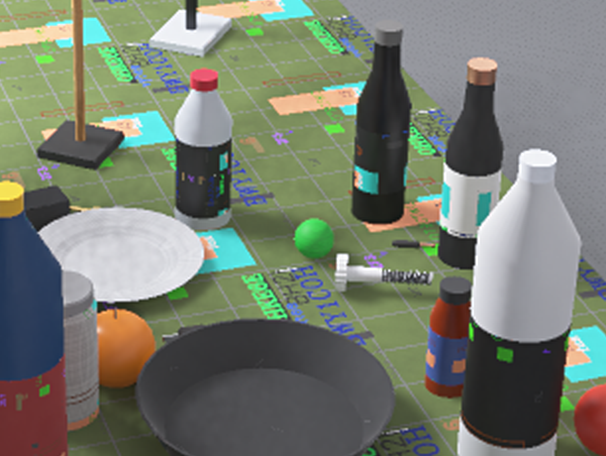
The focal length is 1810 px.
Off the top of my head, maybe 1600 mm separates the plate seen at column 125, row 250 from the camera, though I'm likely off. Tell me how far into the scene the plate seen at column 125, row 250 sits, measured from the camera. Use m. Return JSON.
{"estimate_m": 1.96}
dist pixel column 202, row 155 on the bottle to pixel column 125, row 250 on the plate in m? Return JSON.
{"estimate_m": 0.13}
